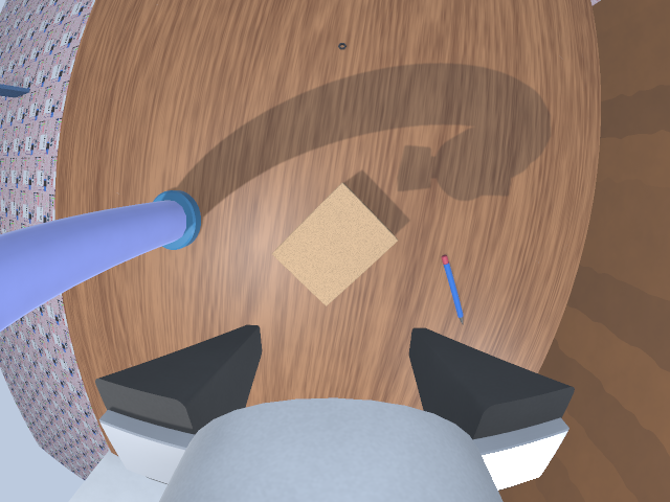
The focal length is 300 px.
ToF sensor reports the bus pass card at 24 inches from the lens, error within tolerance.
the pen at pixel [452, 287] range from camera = 16 inches.
